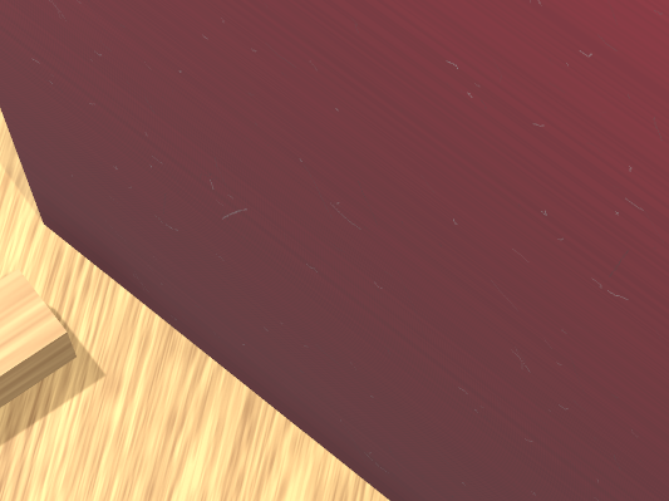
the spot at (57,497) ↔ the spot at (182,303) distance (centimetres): 9.2
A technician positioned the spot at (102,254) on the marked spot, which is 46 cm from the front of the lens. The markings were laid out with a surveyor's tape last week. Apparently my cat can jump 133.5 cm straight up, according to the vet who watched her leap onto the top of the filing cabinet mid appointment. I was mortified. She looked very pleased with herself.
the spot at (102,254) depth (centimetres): 46
